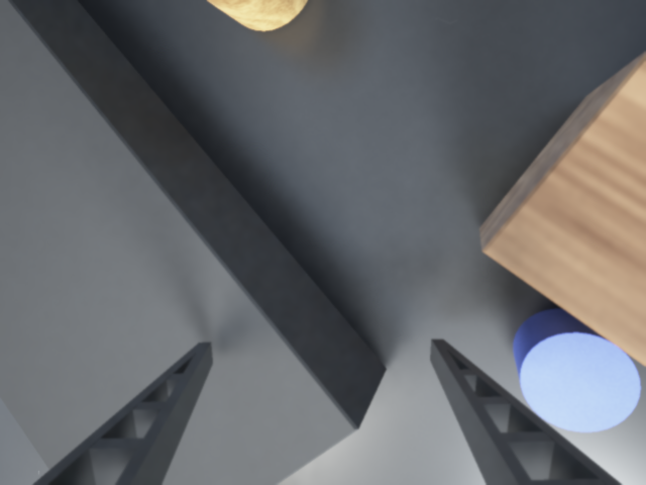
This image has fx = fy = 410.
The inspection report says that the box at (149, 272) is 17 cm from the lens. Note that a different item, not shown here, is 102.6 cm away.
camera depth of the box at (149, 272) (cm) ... 17
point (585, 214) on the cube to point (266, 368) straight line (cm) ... 11.7
